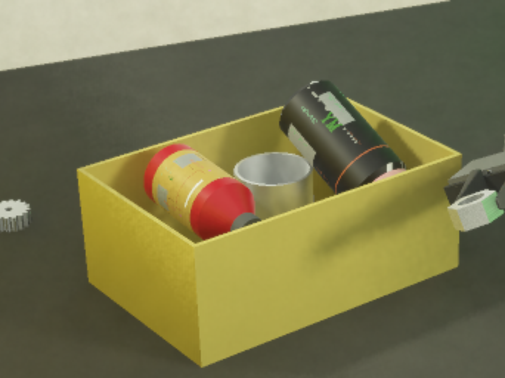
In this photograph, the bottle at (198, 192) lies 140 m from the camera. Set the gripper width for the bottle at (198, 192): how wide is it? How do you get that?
140 m can't be right, so I'll go by the picture.
Distance: about 144.8 cm
Edge pixels: (181, 223), (221, 170)
Size in pixels = sqrt((221 - 181)^2 + (223 - 170)^2) = 66 px
Focal length: about 1590 px
True size = distance * size in pixels / focal length = 144.8 * 66 / 1590 = 6.0 cm
